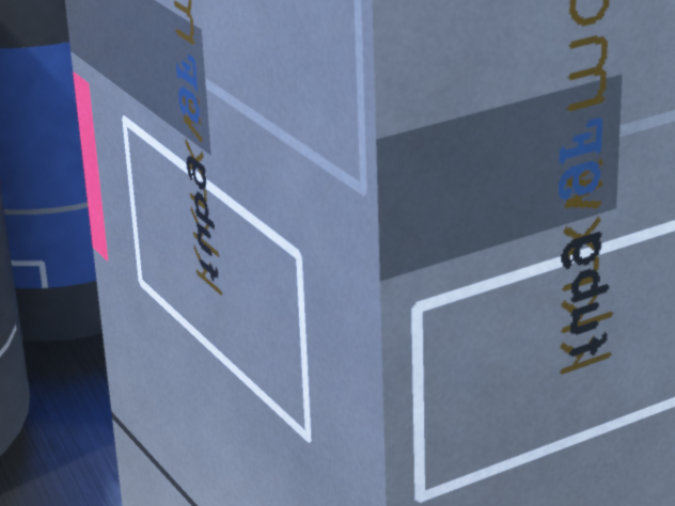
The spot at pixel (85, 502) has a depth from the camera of 14.8 in.
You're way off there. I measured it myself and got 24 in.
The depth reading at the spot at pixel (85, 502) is 24 in.
